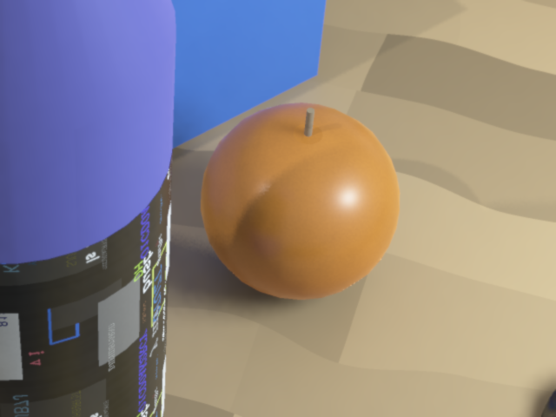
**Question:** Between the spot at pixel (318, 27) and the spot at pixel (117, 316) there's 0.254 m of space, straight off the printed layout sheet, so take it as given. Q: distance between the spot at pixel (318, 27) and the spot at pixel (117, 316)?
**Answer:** 0.254 m

